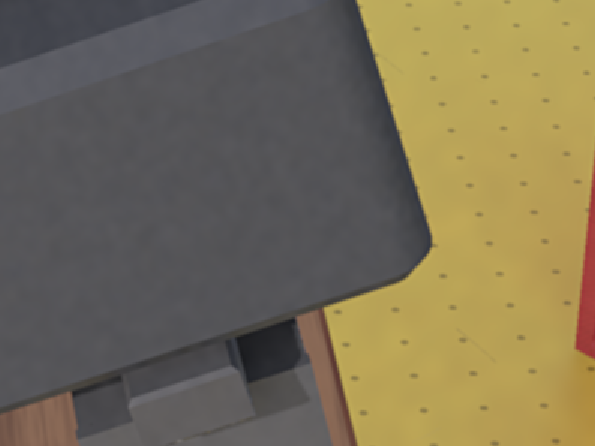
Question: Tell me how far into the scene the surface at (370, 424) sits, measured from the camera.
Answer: The surface at (370, 424) has a depth from the camera of 1771 mm.

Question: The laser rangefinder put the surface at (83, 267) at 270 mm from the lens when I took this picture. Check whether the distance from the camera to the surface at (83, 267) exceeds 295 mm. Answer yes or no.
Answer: No.

